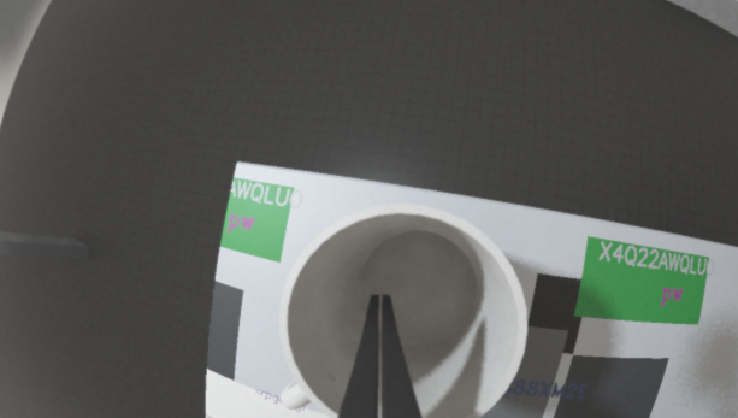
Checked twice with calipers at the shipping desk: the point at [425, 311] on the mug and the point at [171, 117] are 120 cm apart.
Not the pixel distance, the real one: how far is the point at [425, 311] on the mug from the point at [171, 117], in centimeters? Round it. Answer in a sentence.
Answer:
I get 120 cm.
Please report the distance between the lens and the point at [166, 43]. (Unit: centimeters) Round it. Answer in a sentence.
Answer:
The camera is 110 cm from the point at [166, 43].
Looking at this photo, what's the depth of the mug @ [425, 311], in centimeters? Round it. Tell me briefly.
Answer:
Depth: 16 cm.
